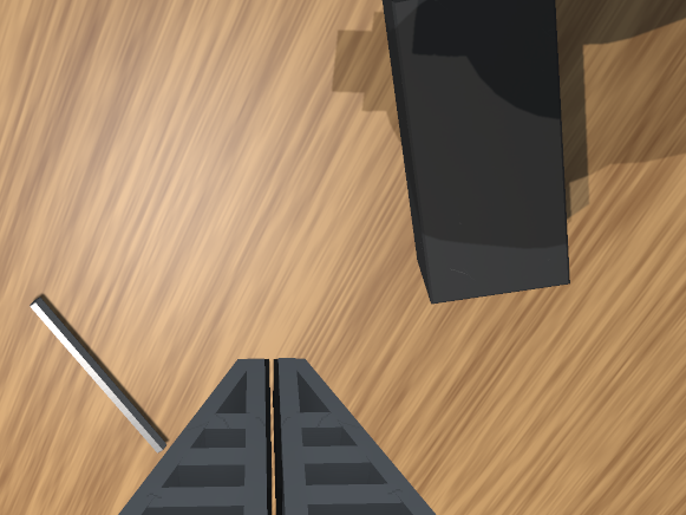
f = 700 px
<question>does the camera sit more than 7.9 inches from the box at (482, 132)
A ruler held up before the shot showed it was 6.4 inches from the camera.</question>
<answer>nope</answer>
